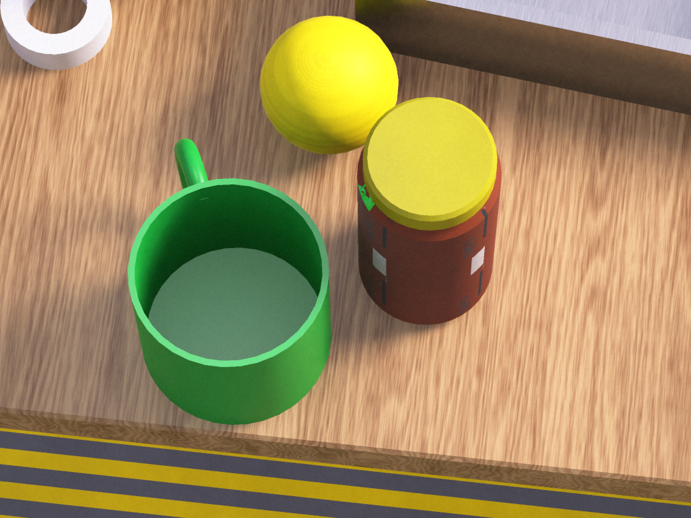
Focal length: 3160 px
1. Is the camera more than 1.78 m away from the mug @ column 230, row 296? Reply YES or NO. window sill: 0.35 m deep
NO
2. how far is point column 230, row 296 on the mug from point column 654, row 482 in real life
0.22 m
